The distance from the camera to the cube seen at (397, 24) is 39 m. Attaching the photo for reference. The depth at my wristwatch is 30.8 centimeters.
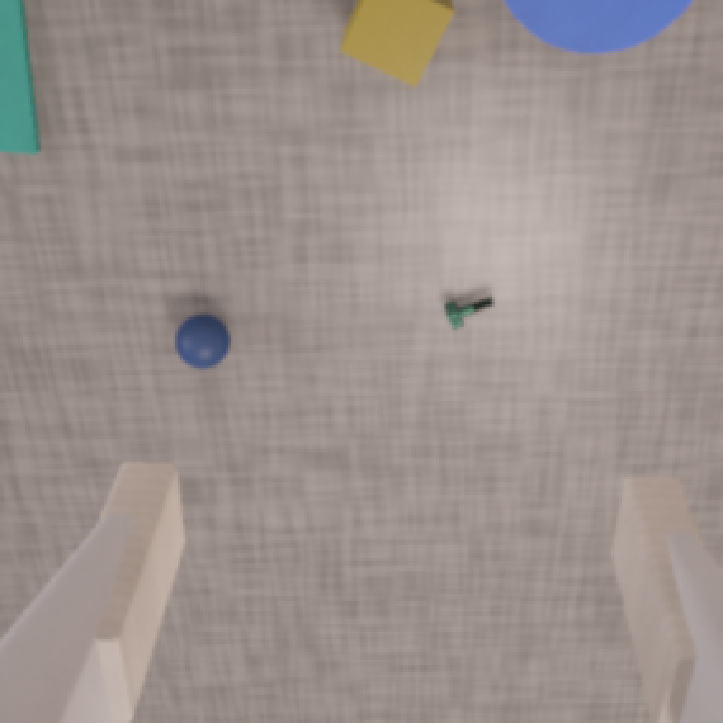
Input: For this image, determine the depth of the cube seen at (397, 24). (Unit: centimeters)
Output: 39 m can't be right. It looks like about 39.2 centimeters.
